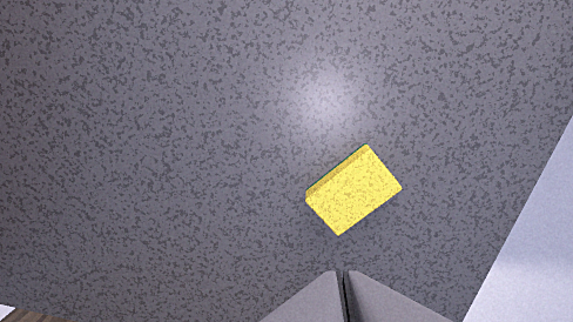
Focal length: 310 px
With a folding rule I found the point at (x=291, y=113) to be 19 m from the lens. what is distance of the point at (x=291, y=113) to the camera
That 19 m doesn't fit this picture. I'd estimate 0.409 m.

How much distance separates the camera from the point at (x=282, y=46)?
0.385 m

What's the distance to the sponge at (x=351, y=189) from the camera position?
0.395 m

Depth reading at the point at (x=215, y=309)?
0.515 m

